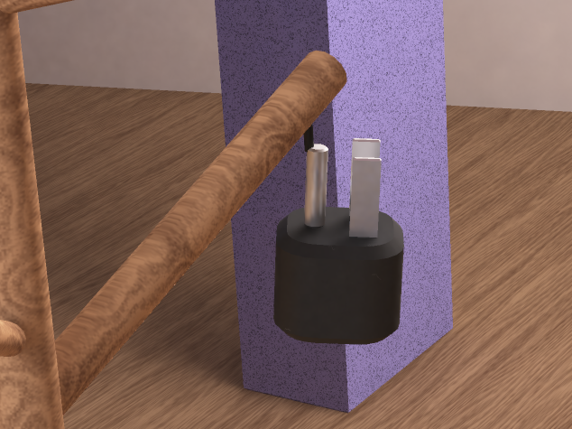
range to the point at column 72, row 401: 382 mm
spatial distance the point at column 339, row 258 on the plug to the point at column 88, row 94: 3641 mm
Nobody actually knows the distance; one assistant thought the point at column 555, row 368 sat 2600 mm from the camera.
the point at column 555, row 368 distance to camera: 2733 mm
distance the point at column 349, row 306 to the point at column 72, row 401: 82 mm
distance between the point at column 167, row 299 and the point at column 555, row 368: 639 mm
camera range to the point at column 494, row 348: 2806 mm
